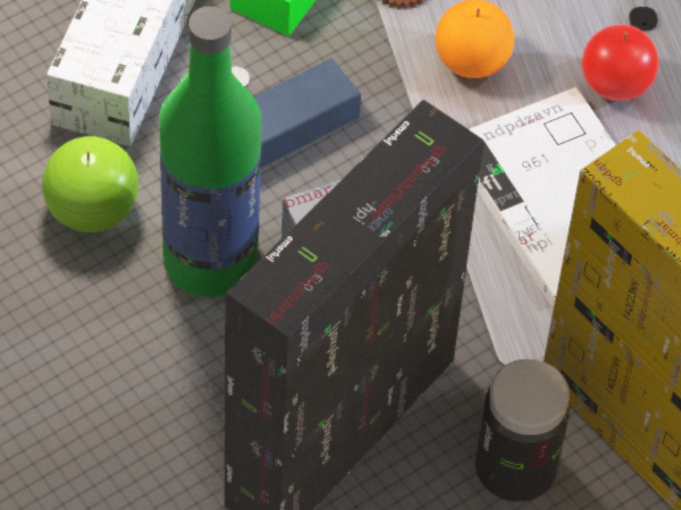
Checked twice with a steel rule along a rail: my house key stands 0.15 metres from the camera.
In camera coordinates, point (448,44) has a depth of 2.26 metres.
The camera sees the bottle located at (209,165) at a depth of 2.03 metres.
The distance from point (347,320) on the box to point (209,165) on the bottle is 0.21 metres.
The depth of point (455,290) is 2.05 metres.
